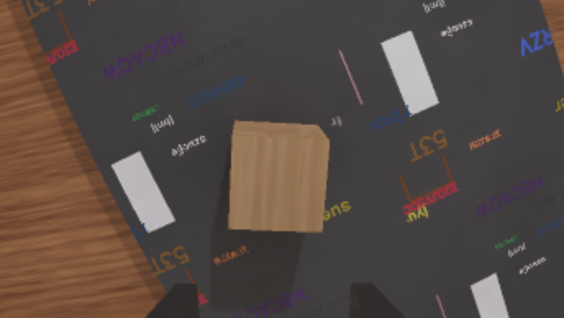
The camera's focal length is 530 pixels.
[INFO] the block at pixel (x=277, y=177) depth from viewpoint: 0.15 meters.
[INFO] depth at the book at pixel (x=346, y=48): 0.17 meters.
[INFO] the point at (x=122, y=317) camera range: 0.2 meters.
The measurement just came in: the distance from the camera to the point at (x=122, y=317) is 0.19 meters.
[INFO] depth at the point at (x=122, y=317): 0.19 meters.
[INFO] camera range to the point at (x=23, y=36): 0.17 meters.
